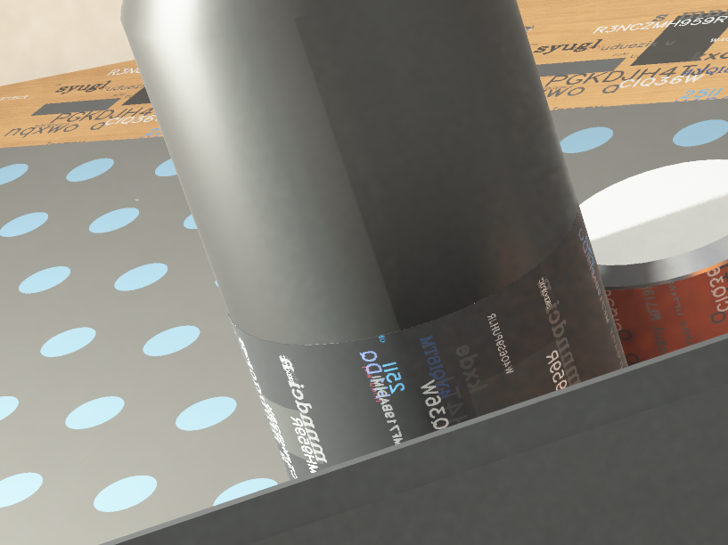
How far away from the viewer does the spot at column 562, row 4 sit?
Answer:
Approx. 334.5 centimetres.
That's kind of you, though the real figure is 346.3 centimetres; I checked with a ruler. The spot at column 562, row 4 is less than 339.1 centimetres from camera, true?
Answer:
No.
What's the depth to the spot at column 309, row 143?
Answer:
Approx. 62.1 centimetres.
